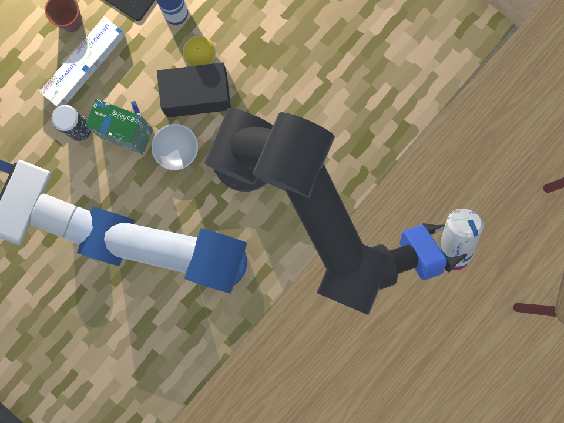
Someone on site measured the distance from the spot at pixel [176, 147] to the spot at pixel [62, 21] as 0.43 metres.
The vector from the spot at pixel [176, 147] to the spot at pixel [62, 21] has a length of 0.43 metres.
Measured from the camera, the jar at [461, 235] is 1.97 metres away.
